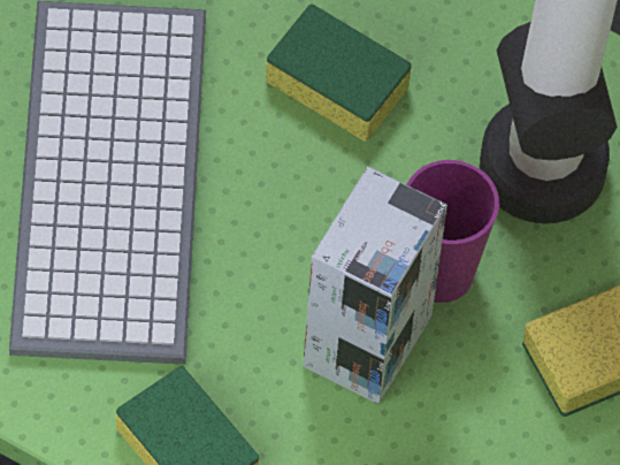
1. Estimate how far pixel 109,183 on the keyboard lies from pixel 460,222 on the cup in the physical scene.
approx. 0.9 ft
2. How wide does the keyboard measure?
approx. 0.4 ft
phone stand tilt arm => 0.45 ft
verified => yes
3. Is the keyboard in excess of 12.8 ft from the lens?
no
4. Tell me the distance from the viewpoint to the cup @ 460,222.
approx. 10.7 ft
